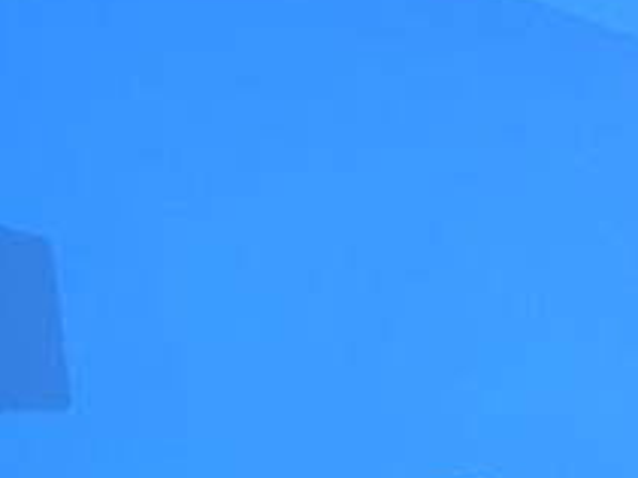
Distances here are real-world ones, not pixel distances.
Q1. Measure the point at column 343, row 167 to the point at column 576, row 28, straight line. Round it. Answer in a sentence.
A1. In the real scene, the point at column 343, row 167 and the point at column 576, row 28 are separated by 3 cm, point to point.

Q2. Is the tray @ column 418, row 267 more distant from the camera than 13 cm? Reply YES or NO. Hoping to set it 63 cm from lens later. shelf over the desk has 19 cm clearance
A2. YES

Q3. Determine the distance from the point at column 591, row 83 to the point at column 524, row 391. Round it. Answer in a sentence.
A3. The straight-line distance between the point at column 591, row 83 and the point at column 524, row 391 is 3 cm.

